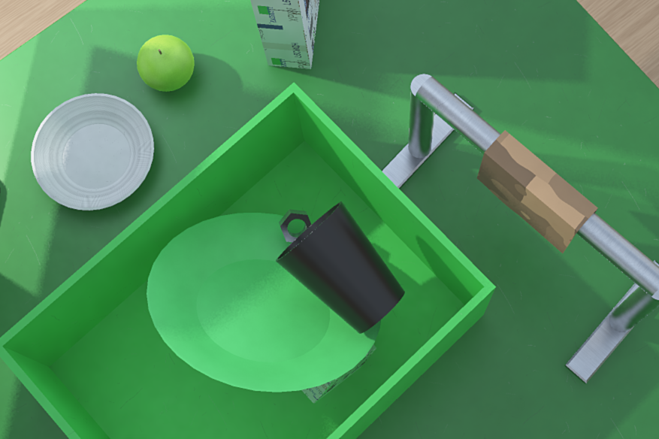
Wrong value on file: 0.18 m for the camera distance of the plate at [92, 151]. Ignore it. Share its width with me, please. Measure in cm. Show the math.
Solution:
Depth ≈ 138.7 cm
Opposite edges: (37, 179), (147, 124)
Size in the image = √((147 − 37)² + (179 − 124)²) = 123 px
Focal length ≈ 1190 px
Actual size = depth × size in the image / focal length = 138.7 × 123 / 1190 = 14.3 cm
